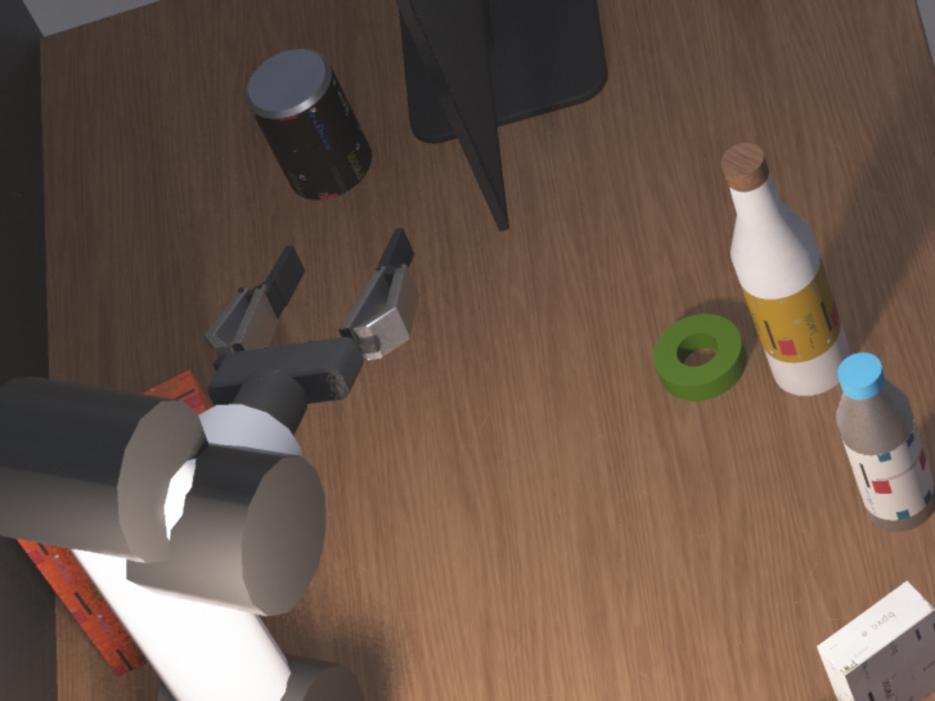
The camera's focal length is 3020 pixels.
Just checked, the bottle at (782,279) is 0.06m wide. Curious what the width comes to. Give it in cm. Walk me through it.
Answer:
Actual size = 6.0 cm, as given
Answer: 6.0 cm
